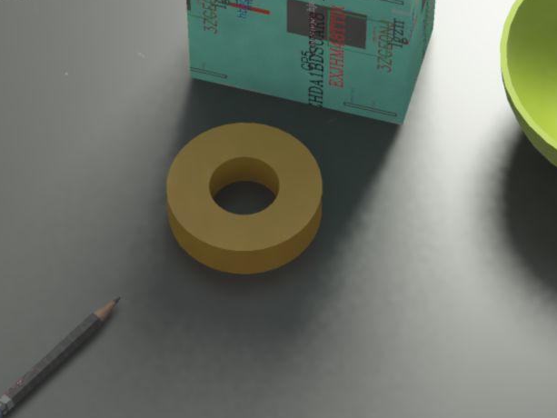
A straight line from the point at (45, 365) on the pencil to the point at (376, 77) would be 20.3 centimeters long.
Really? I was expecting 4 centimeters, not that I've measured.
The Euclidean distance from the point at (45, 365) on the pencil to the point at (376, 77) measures 20.3 centimeters.
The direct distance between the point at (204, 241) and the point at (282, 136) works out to 6.7 centimeters.
